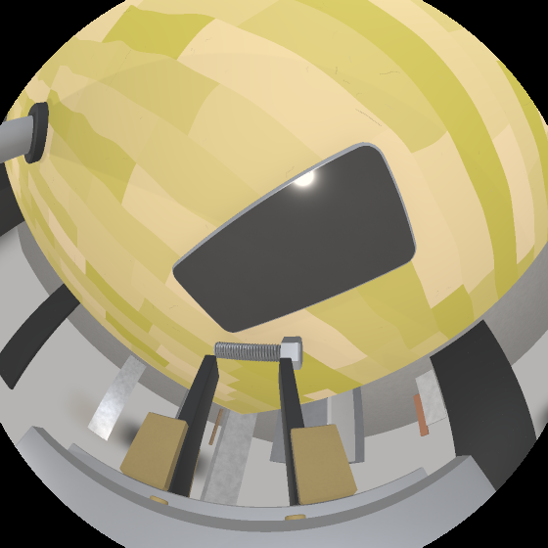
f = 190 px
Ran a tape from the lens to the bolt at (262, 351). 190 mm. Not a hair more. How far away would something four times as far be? That comes to 760 mm.
